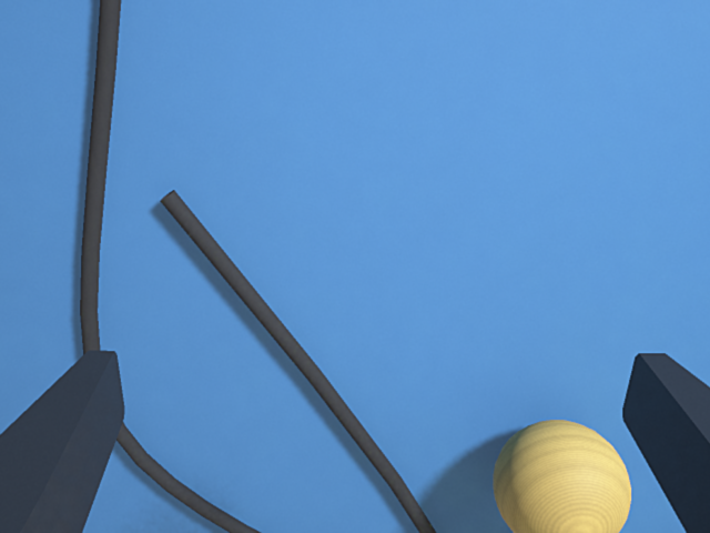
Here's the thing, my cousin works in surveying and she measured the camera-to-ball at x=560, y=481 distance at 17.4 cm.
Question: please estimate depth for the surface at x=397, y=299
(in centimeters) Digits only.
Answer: 18.5

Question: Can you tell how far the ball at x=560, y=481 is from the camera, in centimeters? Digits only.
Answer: 17.4

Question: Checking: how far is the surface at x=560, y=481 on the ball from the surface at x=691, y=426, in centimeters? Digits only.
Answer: 9.6

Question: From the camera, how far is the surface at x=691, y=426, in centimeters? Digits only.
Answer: 8.5

